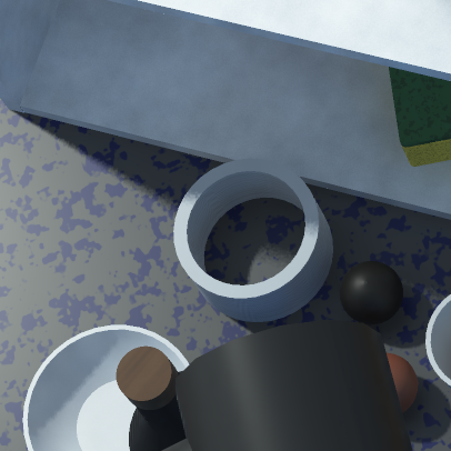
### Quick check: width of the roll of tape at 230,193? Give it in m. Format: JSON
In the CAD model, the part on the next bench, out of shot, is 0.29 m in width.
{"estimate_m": 0.09}

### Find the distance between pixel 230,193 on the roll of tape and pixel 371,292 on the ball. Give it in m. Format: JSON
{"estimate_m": 0.12}

